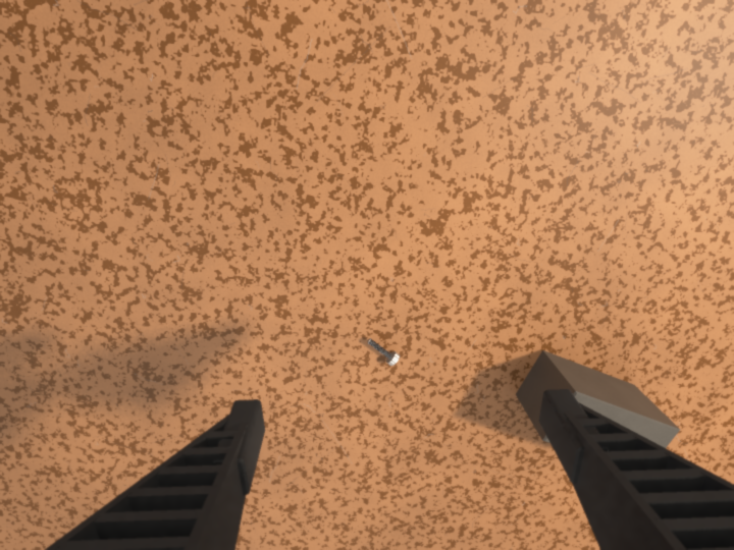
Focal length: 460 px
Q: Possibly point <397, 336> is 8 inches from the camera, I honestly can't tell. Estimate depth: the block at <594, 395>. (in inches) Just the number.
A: 8
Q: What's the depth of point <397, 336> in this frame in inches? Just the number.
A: 9
